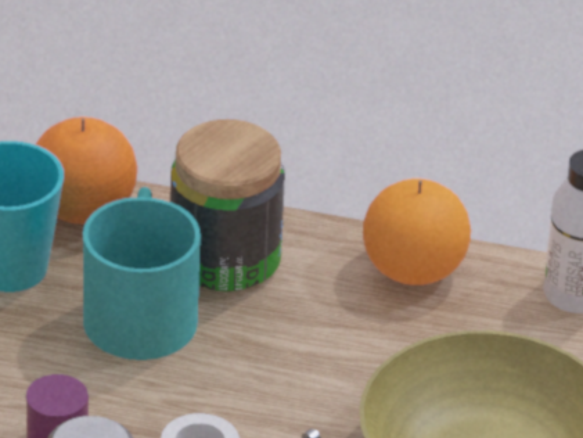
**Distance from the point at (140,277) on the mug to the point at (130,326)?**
about 0.04 metres

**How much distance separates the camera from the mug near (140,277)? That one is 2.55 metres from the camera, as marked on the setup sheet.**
2.55 metres

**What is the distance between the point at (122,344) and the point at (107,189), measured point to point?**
about 0.13 metres

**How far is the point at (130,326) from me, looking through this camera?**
about 2.58 metres

